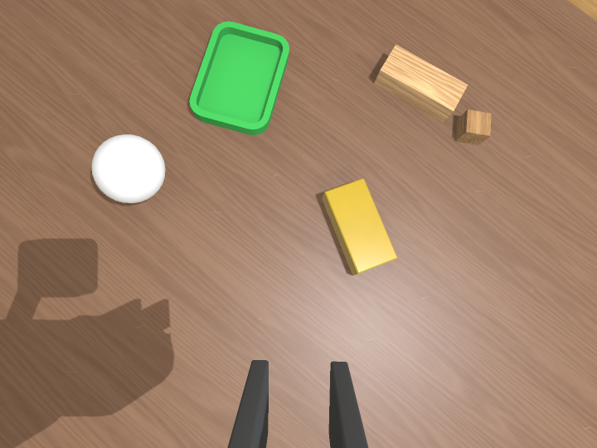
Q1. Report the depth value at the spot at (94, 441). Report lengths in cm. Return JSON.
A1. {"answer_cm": 38.6}

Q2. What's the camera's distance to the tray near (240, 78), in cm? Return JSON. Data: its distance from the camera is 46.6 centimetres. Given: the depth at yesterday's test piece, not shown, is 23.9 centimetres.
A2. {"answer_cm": 46.6}

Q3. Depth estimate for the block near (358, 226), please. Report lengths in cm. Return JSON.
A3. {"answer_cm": 41.6}

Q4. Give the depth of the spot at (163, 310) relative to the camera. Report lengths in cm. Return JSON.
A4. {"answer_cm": 41.3}

